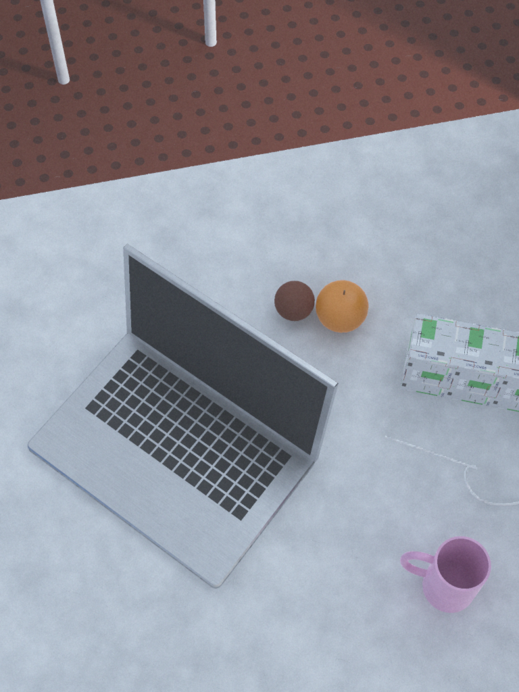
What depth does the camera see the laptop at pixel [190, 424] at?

It's roughly 1.49 metres from the lens.

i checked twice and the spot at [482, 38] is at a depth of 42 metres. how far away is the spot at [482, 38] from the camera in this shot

That 42 metres doesn't fit this picture. I'd estimate 2.82 metres.

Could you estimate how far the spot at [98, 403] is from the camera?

1.5 metres, roughly.

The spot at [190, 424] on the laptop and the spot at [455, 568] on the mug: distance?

Around 0.39 metres, point to point.

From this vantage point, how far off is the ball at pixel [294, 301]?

Looks like 1.53 metres.

